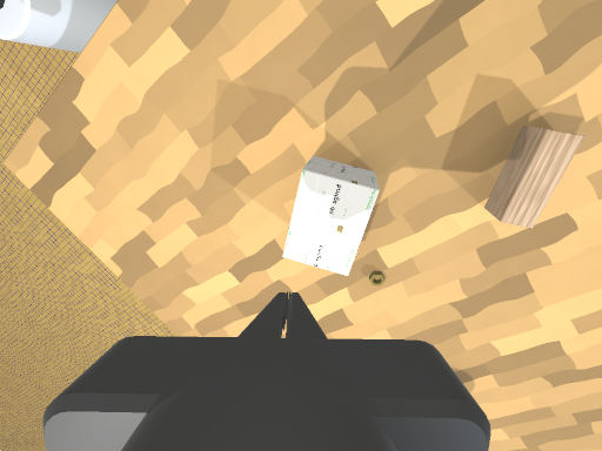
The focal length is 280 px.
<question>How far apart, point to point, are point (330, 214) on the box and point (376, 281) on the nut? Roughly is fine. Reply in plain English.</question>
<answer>The distance is about 14 cm.</answer>
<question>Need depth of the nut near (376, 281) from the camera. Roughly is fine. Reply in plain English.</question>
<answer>35 cm from the camera.</answer>
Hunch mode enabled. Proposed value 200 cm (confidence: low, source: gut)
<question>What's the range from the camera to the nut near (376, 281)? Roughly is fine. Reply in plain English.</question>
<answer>I'd say 35 cm.</answer>
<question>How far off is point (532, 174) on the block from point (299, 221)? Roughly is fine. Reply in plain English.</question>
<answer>They're about 20 cm apart.</answer>
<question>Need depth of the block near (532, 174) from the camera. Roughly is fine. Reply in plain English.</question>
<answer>Depth: 24 cm.</answer>
